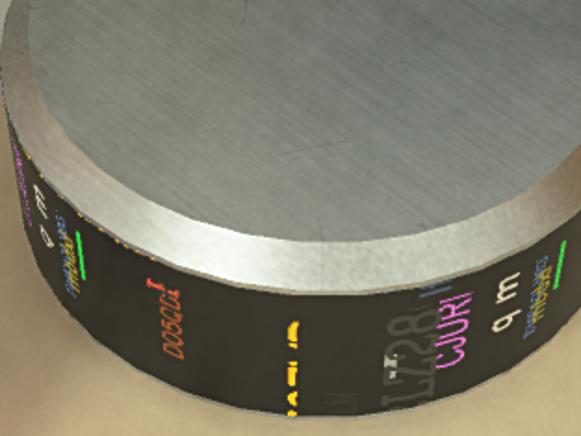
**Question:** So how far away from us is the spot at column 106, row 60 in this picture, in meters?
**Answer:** 0.237 m.

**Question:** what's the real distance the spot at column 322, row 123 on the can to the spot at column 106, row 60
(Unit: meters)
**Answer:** 0.029 m.

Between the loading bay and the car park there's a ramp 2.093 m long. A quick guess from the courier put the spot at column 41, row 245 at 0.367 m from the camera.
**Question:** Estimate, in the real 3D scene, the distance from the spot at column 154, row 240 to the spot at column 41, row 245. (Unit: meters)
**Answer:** 0.03 m.

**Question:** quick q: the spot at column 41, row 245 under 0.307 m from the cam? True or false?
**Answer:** True.

